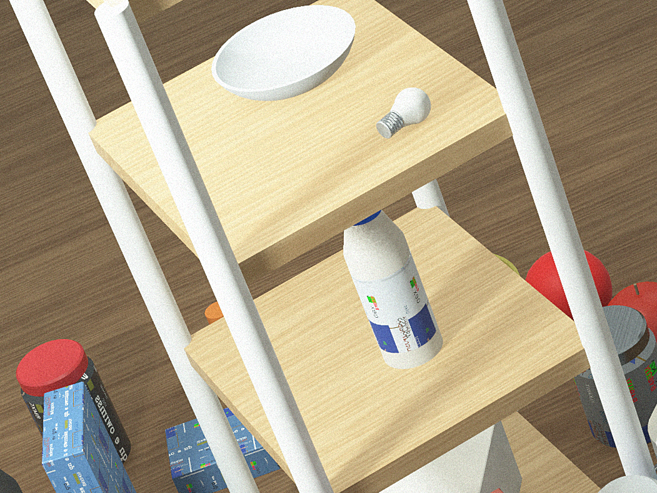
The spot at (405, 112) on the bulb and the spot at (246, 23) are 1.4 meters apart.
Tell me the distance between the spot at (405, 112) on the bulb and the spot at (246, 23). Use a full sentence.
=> Going straight from the spot at (405, 112) on the bulb to the spot at (246, 23) covers 1.4 meters.
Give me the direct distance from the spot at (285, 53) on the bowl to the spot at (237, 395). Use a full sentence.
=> Measured in 3D, the distance from the spot at (285, 53) on the bowl to the spot at (237, 395) is 0.31 meters.
